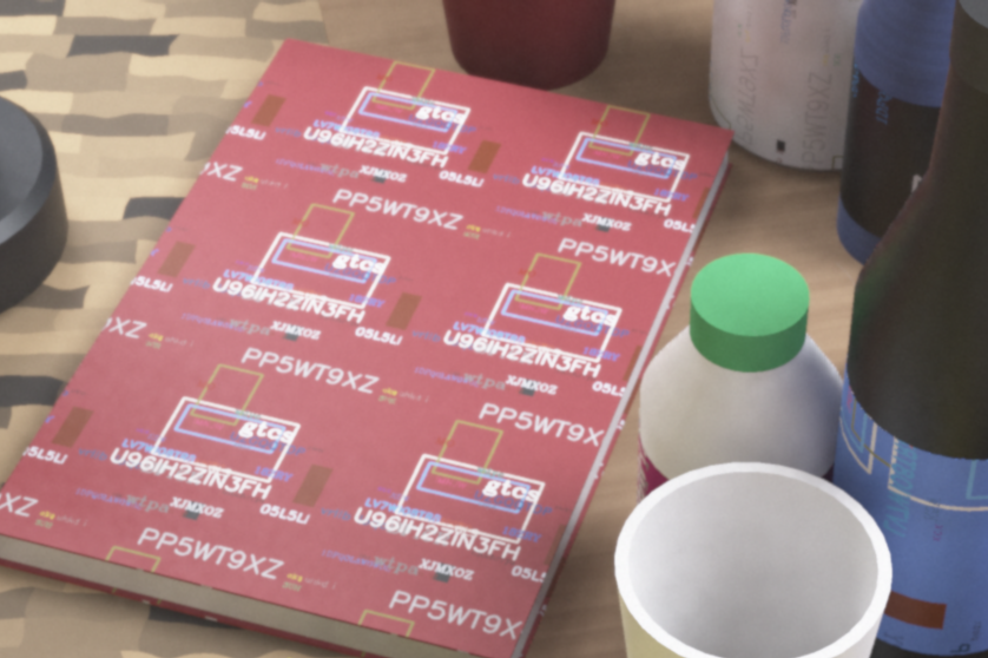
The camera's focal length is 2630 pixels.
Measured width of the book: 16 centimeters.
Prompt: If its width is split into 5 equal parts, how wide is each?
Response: 3.2 centimeters.

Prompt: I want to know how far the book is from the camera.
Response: About 78.2 centimeters.

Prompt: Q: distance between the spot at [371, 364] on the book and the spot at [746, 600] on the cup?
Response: About 16.3 centimeters.

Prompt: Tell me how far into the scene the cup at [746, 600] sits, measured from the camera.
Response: About 67.5 centimeters.

